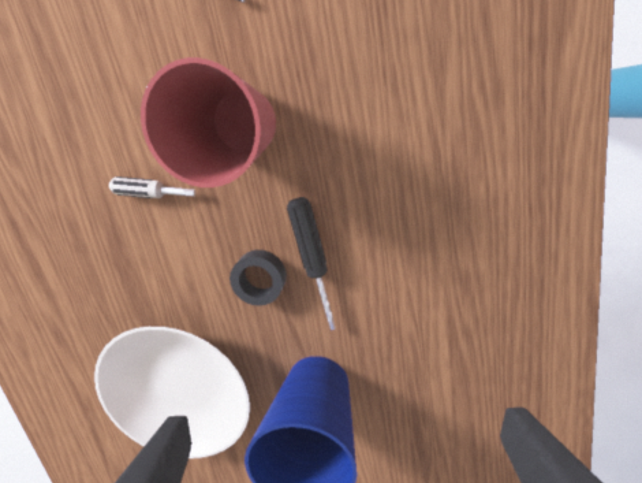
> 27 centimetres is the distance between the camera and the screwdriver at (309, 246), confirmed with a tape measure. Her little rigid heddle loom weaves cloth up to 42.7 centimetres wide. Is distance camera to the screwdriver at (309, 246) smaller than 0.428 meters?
Yes
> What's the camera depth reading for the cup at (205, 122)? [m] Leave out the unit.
0.253
